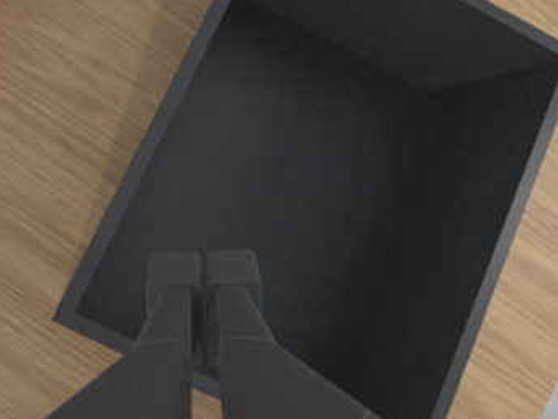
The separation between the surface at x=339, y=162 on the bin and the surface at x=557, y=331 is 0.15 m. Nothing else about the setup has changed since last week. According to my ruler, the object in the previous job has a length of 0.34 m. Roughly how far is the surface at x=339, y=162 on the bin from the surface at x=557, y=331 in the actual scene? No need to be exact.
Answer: 0.15 m
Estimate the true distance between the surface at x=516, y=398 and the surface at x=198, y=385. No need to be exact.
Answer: 0.21 m
